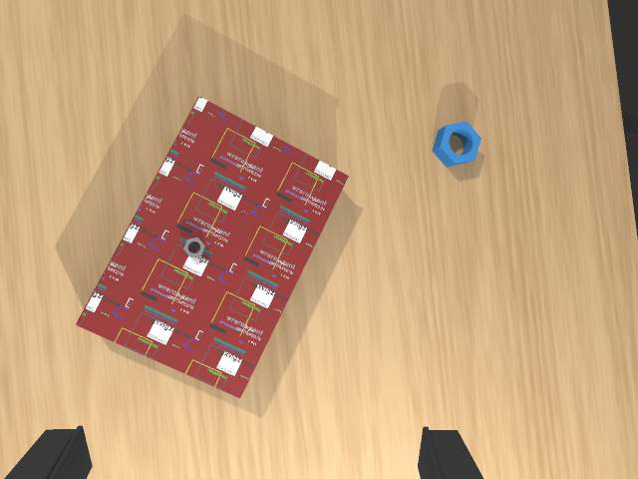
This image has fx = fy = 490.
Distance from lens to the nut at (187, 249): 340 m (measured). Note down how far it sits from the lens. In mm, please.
That 340 m doesn't fit this picture. I'd estimate 339 mm.
